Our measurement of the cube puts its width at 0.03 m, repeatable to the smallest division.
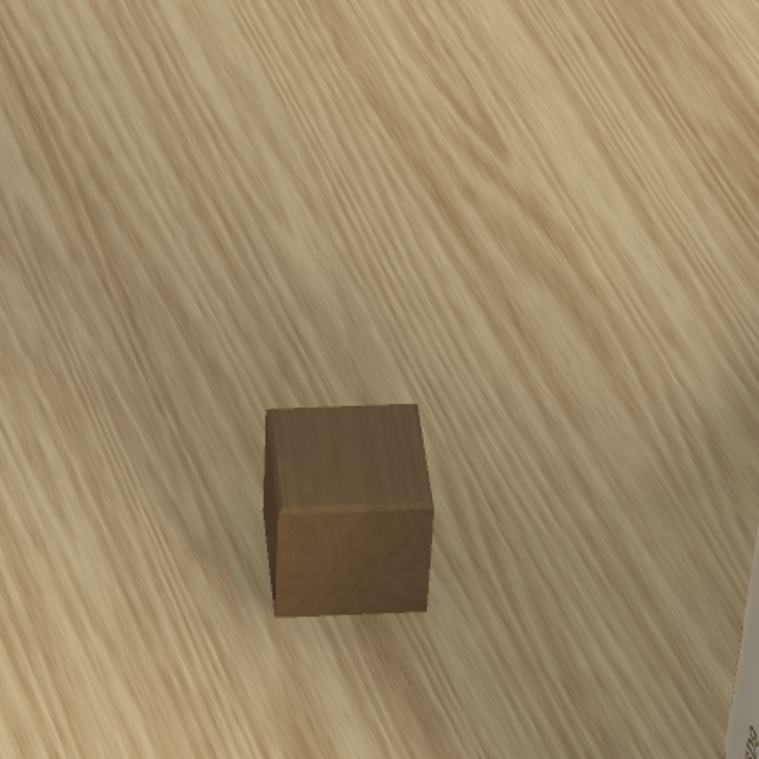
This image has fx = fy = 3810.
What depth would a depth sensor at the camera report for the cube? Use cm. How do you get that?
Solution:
Real span = 3.0 cm (your figure)
Edge pixels: (264, 513), (432, 507)
Span in the image = sqrt((432 - 264)^2 + (513 - 507)^2) = 168 px
Depth = focal length * real span / span in the image = 3810 * 3.0 / 168 = 68.0 cm
